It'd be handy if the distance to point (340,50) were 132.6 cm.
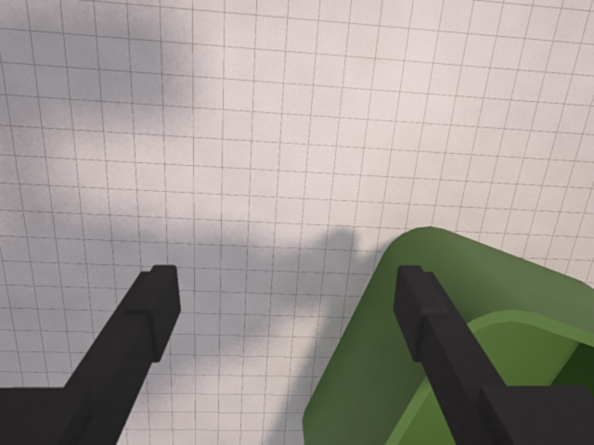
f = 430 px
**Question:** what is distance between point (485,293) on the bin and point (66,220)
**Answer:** 14.7 cm.

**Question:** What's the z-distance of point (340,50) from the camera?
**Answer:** 14.9 cm.

